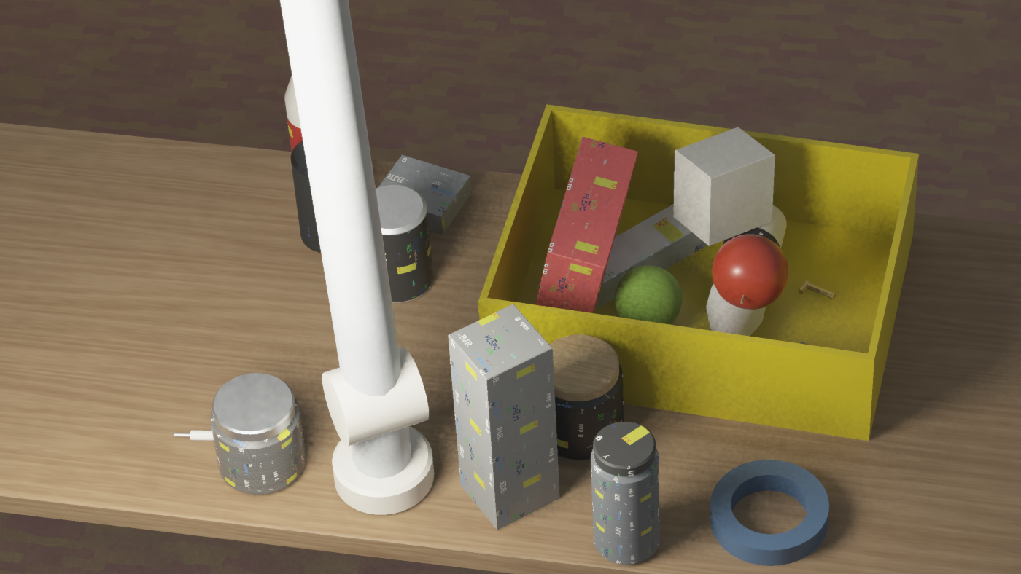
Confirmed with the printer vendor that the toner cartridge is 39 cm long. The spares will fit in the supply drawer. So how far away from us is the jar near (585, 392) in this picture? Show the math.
Actual size ≈ 11.4 cm
Edge pixels: (584, 335), (592, 449)
Apparent size = √((592 - 584)² + (449 - 335)²) = 114 px
Focal length ≈ 3010 px
Depth = focal length · actual size / apparent size = 3010 · 11.4 / 114 = 301.0 cm
